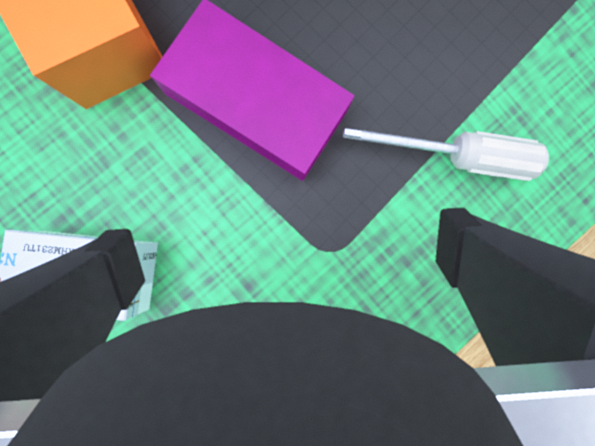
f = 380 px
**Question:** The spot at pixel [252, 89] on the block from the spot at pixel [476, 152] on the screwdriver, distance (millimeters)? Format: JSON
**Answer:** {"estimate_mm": 130}

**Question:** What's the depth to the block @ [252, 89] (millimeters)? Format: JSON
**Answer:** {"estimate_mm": 203}

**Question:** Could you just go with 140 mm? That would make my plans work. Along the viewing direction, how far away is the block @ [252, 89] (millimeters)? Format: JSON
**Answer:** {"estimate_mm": 203}

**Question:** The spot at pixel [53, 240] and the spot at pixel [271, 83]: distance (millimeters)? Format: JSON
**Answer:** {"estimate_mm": 135}

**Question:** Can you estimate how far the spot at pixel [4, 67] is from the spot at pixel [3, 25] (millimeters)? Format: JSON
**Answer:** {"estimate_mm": 25}

